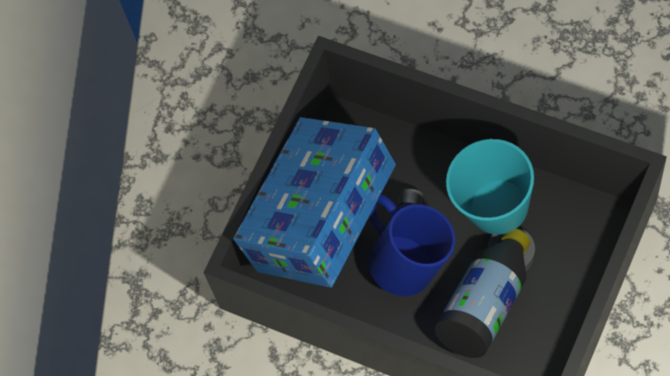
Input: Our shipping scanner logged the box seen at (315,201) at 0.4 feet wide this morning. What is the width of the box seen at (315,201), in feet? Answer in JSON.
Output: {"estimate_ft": 0.4}
